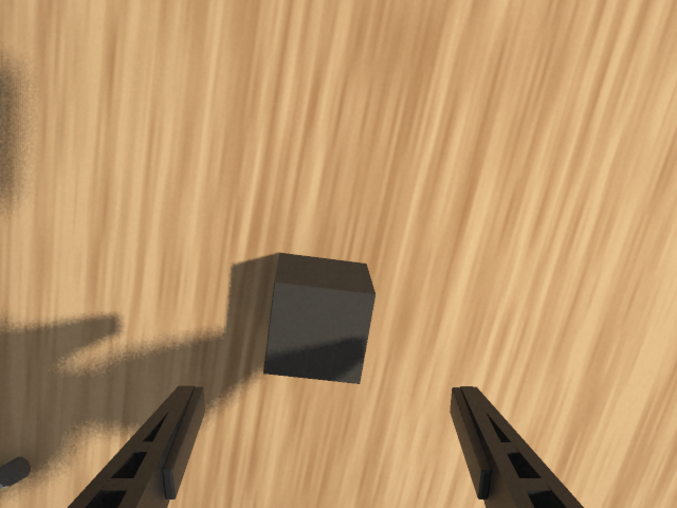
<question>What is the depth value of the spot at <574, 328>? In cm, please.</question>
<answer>Approximately 22.7 cm.</answer>
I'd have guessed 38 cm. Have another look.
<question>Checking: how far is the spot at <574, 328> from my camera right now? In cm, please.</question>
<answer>Approximately 22.7 cm.</answer>
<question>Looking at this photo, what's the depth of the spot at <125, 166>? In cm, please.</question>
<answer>Approximately 20.1 cm.</answer>
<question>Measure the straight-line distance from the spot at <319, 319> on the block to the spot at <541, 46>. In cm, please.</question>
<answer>Approximately 11.9 cm.</answer>
